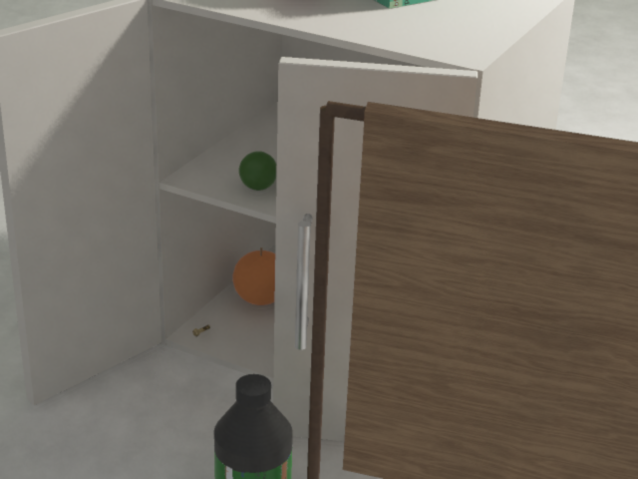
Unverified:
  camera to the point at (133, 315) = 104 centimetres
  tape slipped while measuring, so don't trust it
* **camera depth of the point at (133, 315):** 127 centimetres
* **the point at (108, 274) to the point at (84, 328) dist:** 6 centimetres
